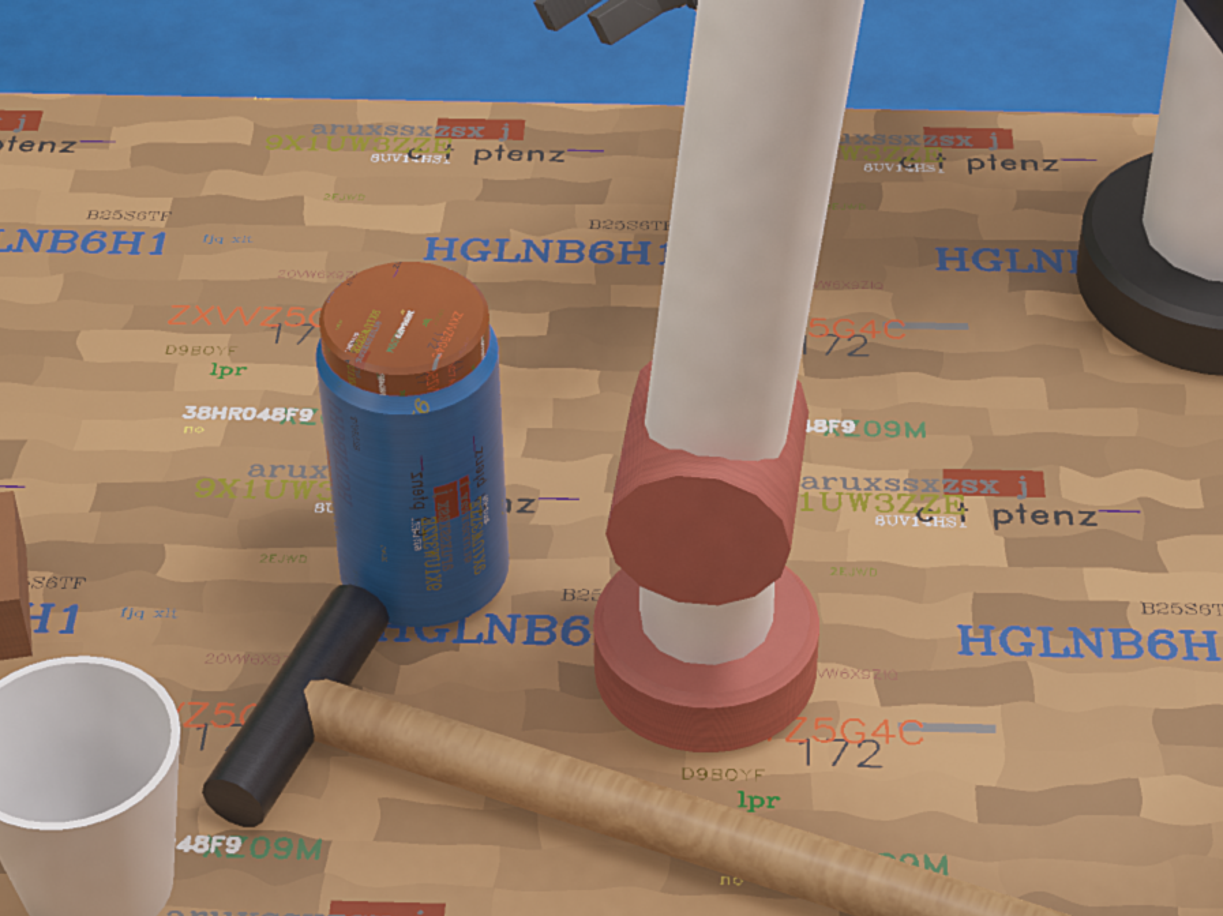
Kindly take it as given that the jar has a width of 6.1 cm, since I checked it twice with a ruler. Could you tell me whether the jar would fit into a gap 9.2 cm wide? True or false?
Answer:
true
